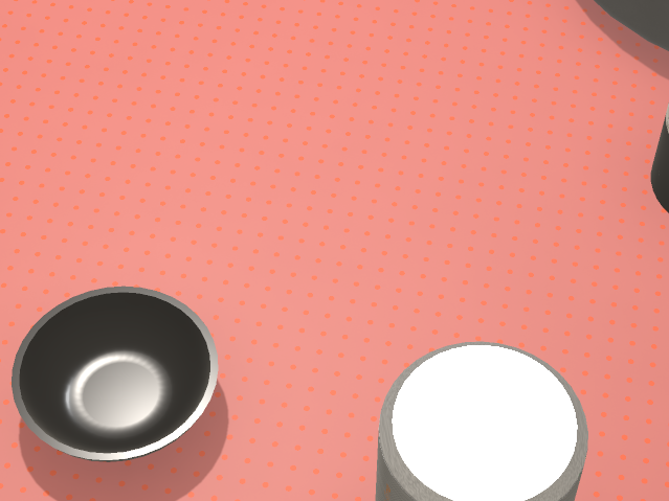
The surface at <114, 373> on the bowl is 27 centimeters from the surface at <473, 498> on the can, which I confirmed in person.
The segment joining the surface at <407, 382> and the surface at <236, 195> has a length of 28.2 centimeters.
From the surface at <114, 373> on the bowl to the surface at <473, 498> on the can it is 27 centimeters.
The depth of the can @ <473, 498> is 58.7 centimeters.
